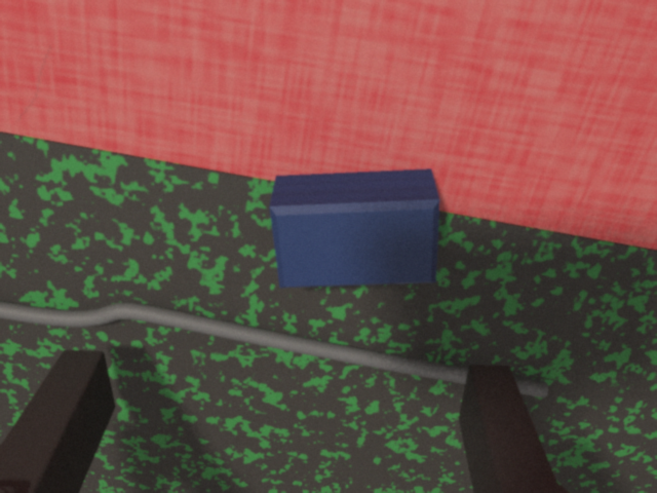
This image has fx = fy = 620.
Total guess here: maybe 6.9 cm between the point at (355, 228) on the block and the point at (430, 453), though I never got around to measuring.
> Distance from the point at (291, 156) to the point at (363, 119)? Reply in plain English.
Somewhere around 1.8 cm.
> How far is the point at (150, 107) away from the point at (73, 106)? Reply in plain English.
Approximately 1.6 cm.
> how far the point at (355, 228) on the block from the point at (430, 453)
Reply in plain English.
Around 9.5 cm.
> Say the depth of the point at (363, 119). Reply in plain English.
13.3 cm from the camera.
